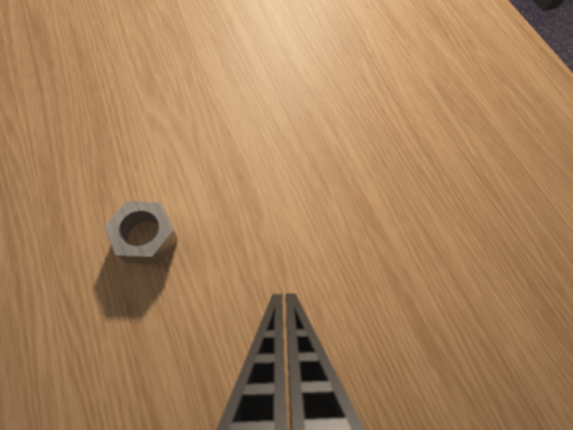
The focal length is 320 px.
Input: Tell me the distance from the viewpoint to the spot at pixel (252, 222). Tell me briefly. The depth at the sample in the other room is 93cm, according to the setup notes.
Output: Estimated at 16.7cm.
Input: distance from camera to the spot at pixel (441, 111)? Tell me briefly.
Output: I'd estimate 21.7cm.
